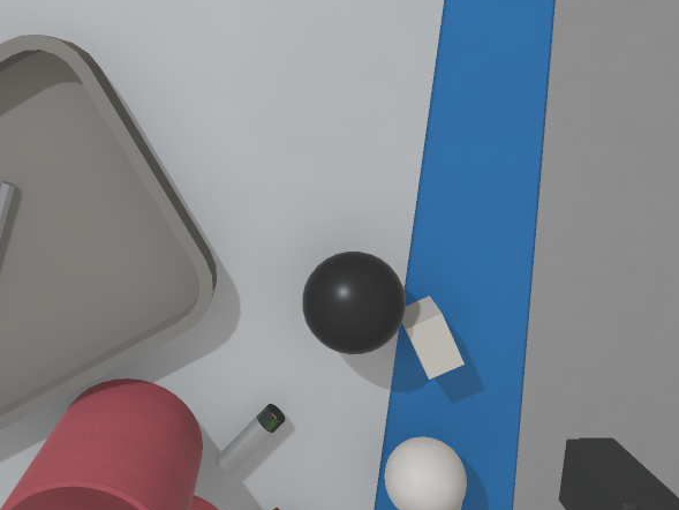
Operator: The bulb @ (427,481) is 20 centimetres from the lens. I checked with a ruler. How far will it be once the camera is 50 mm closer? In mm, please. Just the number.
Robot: 150
